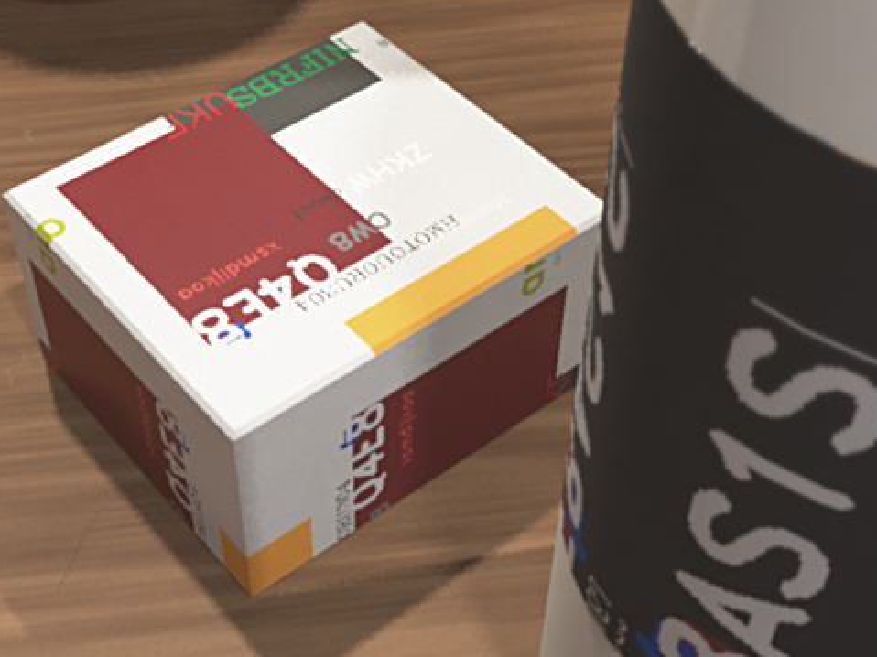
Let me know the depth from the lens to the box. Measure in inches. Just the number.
7.9
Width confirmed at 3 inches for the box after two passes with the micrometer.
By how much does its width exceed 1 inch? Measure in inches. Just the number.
2
